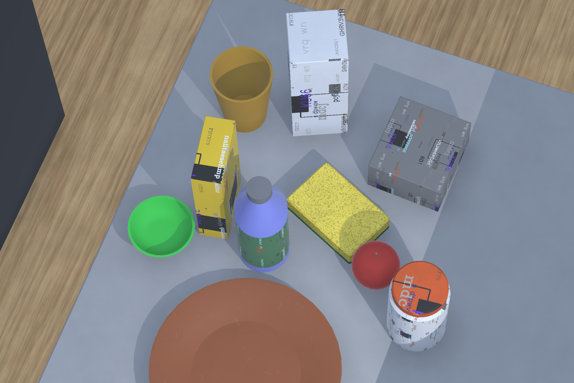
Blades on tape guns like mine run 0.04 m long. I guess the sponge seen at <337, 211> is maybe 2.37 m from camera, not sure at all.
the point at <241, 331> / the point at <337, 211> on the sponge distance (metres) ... 0.19
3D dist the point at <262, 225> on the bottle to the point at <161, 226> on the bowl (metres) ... 0.19
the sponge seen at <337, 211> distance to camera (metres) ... 2.39
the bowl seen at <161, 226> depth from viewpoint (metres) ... 2.41
